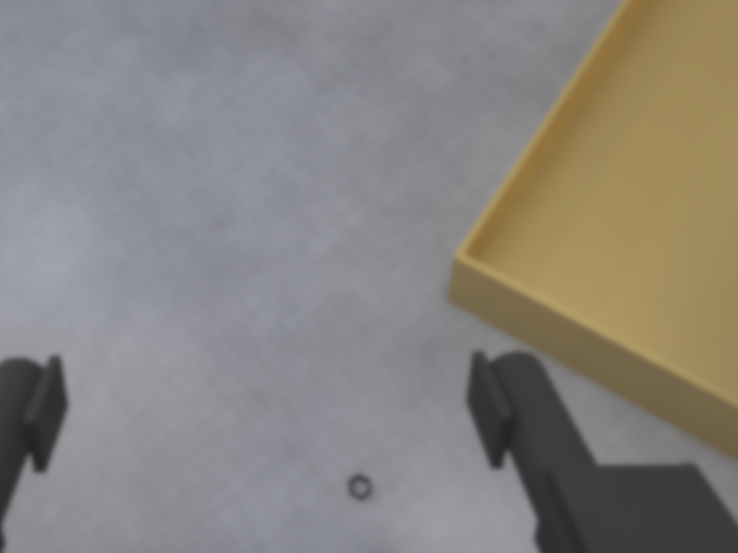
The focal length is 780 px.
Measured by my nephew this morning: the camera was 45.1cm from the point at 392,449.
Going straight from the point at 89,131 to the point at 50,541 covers 28.2cm.
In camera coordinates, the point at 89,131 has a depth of 54.6cm.
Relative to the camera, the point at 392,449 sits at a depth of 45.1cm.
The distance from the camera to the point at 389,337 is 47.8cm.
